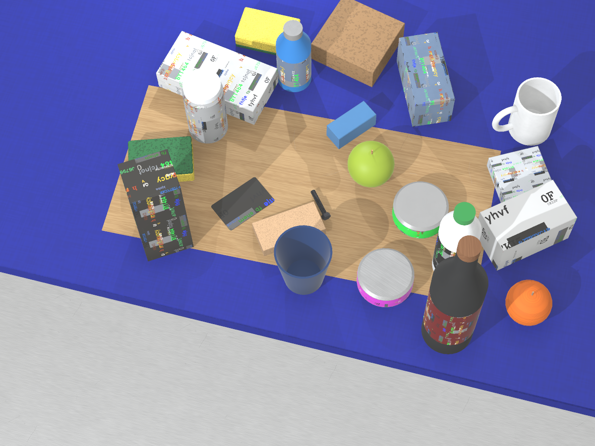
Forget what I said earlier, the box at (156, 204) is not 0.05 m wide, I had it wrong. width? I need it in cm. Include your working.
Depth ≈ 172.0 cm
Edge pixels: (132, 212), (182, 197)
Span in pixels = √((182 − 132)² + (212 − 197)²) = 52 px
Focal length ≈ 1220 px
Physical span = depth × span in pixels ÷ focal length = 172.0 × 52 ÷ 1220 = 7.3 cm
